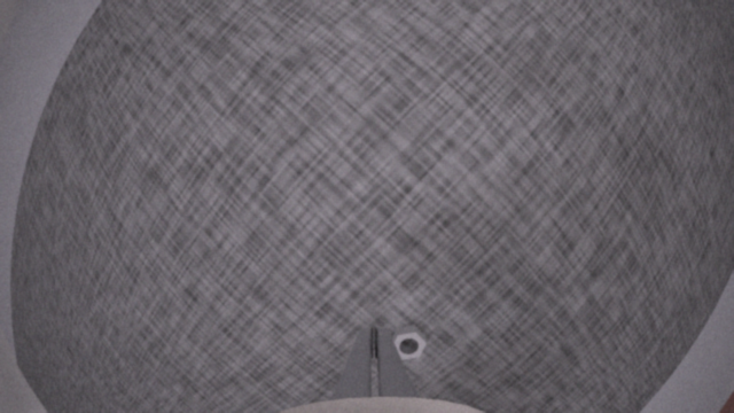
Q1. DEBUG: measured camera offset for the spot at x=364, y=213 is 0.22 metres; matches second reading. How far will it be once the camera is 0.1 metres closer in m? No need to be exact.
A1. 0.12 metres

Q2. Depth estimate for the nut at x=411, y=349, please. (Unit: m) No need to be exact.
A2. 0.22 metres

